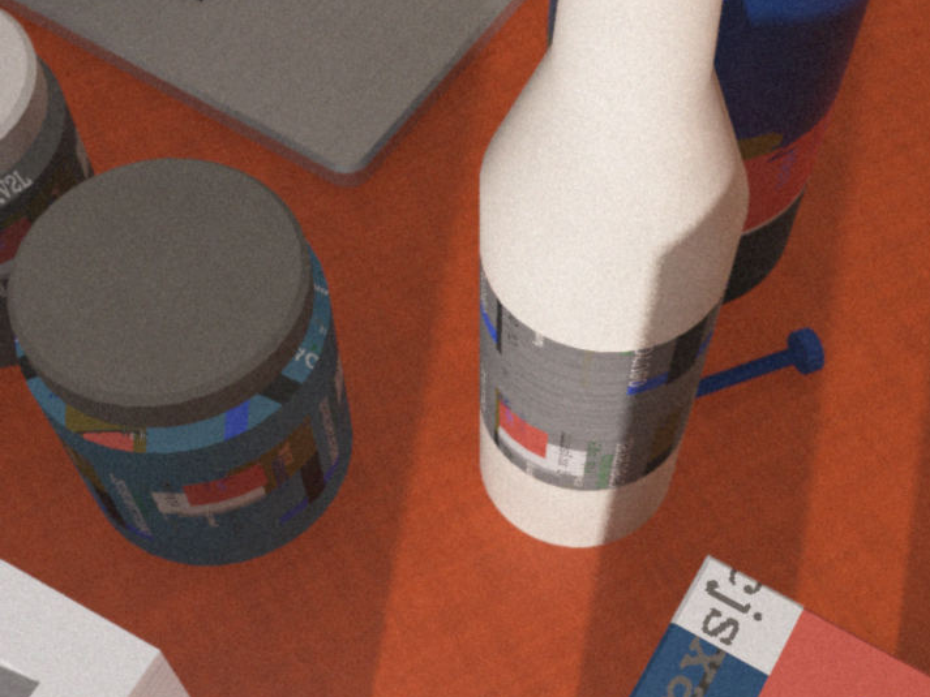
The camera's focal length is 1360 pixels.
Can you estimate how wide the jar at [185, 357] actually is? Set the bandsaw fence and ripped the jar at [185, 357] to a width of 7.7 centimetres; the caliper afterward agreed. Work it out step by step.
Actual size = 7.7 cm, as given
Answer: 7.7 cm
